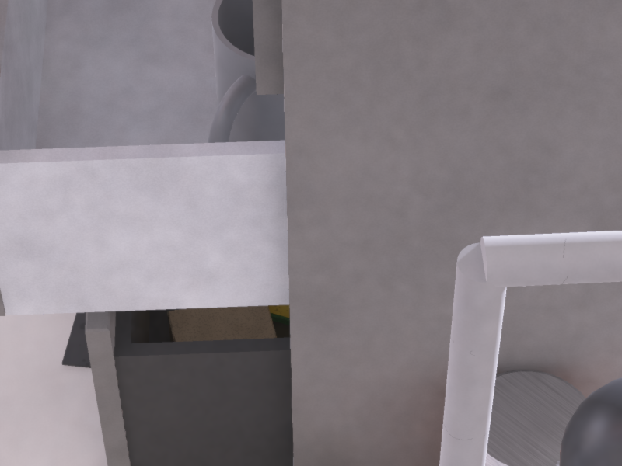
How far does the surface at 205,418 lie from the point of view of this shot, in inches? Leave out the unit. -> 36.2
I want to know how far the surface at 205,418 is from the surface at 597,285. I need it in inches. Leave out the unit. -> 8.9
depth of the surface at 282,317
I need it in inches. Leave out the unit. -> 40
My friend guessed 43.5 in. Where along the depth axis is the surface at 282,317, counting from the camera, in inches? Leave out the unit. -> 40
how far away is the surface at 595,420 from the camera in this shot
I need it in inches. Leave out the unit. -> 25.6
